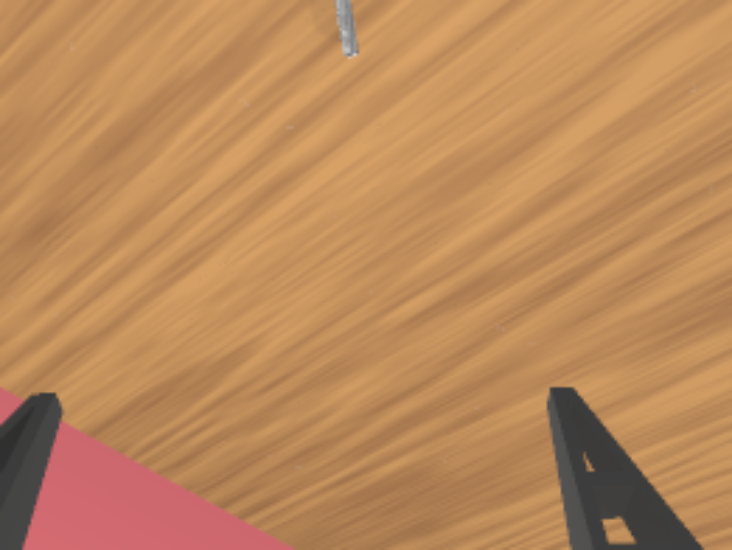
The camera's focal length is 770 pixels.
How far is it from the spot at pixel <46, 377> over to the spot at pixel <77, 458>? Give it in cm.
30 cm

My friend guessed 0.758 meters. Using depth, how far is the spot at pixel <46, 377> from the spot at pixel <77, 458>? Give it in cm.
30 cm

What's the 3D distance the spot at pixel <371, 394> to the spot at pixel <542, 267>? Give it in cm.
12.6 cm

